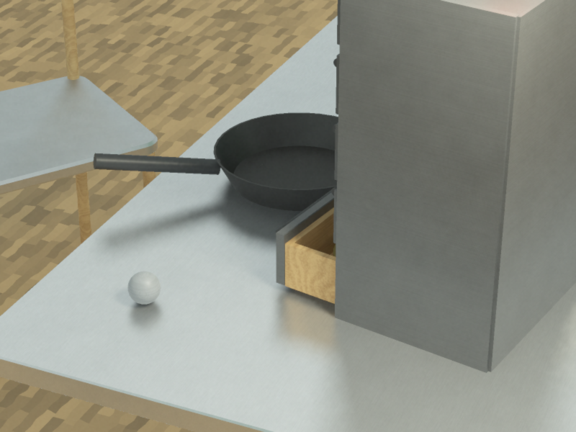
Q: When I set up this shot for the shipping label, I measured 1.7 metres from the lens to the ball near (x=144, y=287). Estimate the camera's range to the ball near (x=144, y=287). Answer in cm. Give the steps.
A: Depth = 170.0 cm (as stated)
So the depth is 170.0 cm.
